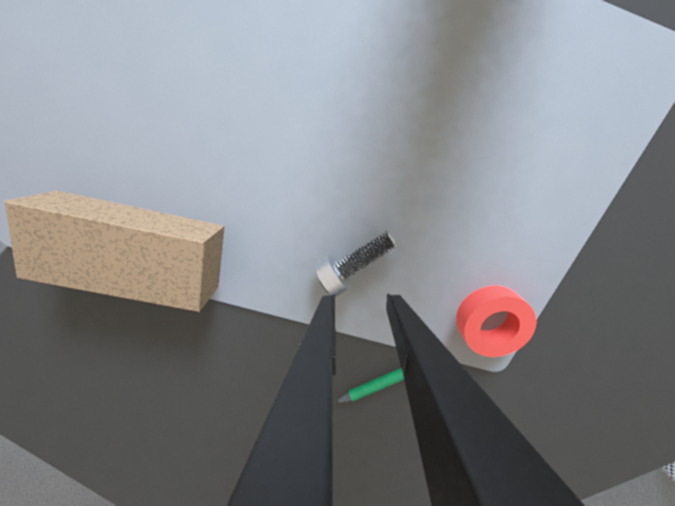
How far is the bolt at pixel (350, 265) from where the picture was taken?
22.5 centimetres
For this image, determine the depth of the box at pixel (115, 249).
19.9 centimetres
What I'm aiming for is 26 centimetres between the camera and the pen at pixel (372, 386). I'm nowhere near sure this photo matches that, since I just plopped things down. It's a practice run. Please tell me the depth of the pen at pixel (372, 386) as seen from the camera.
28.4 centimetres
